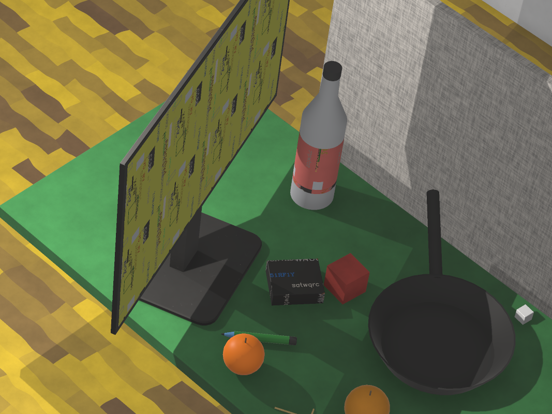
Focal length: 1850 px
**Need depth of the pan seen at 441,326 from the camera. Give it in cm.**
I'd estimate 304 cm.

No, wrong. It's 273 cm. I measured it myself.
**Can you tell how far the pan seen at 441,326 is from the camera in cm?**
It's 273 cm.

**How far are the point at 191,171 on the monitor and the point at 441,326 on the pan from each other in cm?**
It comes to 46 cm.

